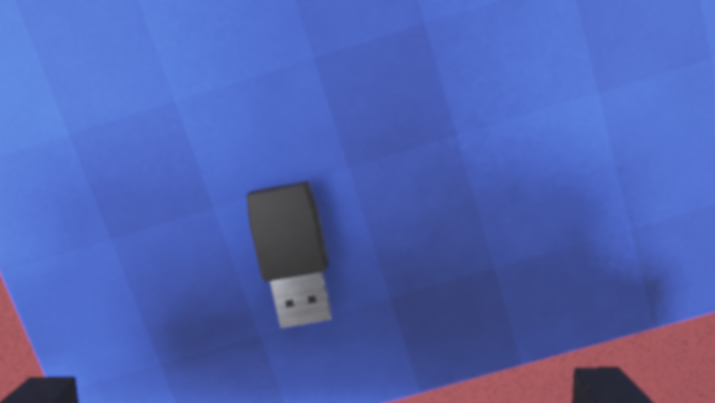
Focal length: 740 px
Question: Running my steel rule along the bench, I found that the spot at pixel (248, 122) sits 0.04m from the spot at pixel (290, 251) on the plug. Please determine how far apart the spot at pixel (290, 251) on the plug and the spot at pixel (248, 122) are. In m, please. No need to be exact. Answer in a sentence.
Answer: The vector from the spot at pixel (290, 251) on the plug to the spot at pixel (248, 122) has a length of 0.04m.

